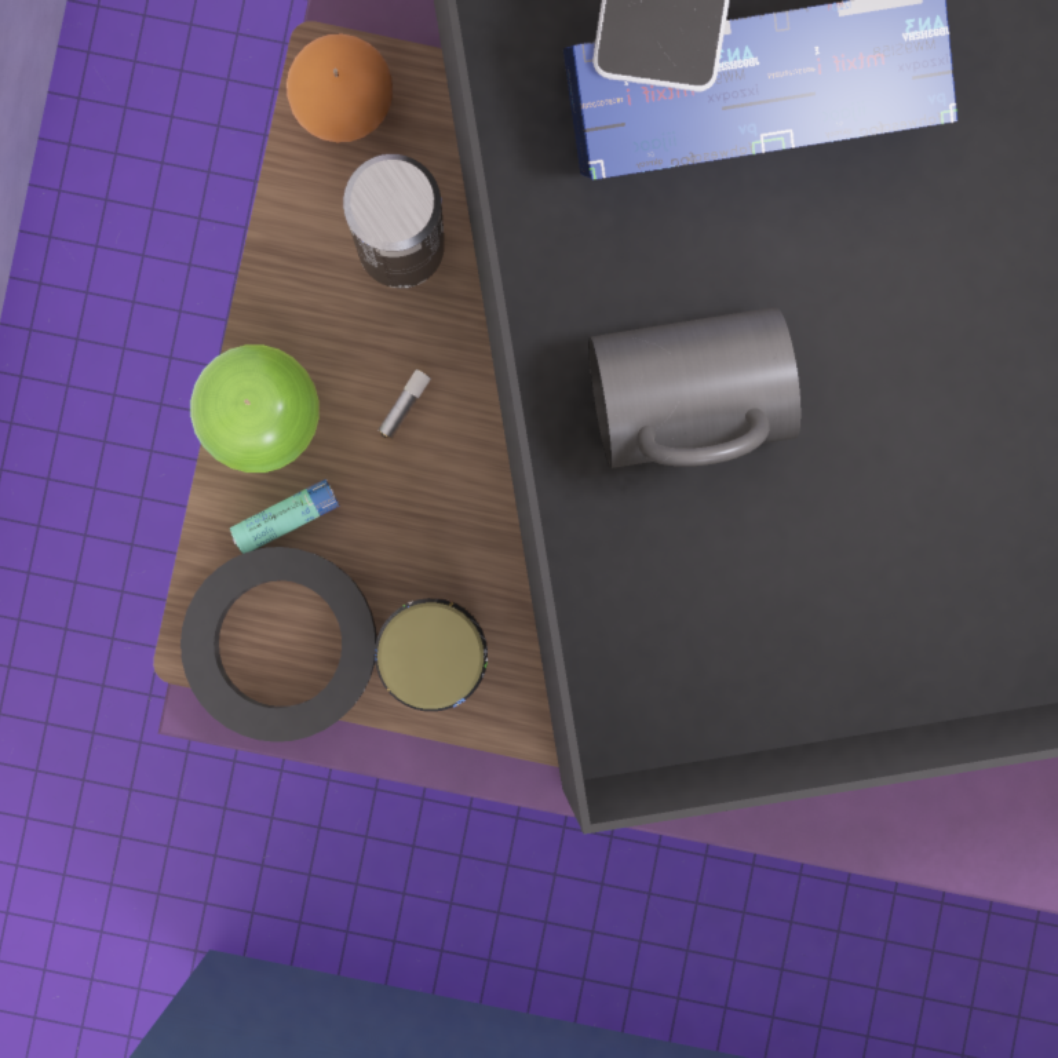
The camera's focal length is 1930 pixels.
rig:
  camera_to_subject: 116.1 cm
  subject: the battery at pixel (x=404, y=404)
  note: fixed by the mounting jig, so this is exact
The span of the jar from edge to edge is 6.1 cm.
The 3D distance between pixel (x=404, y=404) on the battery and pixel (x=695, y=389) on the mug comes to 18.1 cm.
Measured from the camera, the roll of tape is 114.2 cm away.
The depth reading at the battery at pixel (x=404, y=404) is 116.1 cm.
